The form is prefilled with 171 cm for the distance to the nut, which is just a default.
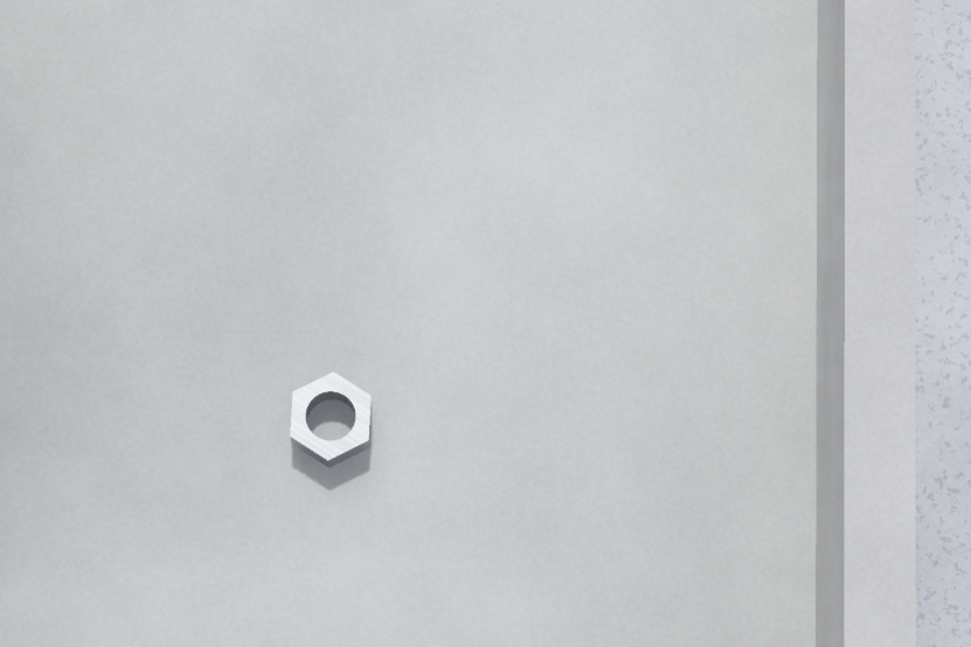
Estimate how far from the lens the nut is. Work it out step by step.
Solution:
Physical size: about 1.3 cm
Opposite edges: (291, 417), (370, 422)
Apparent size = sqrt((370 - 291)^2 + (422 - 417)^2) = 79 px
Focal length: about 5310 px
Depth = focal length * physical size / apparent size = 5310 * 1.3 / 79 = 87.4 cm
